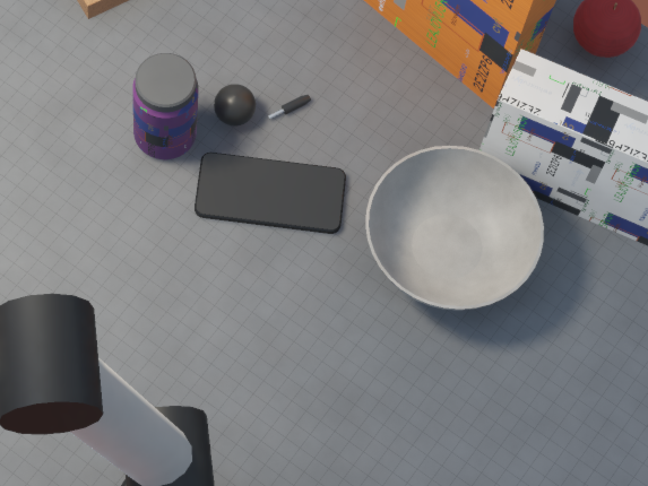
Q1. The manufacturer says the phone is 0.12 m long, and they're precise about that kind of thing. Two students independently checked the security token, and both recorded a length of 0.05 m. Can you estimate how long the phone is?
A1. Based on your figure, 0.12 m.

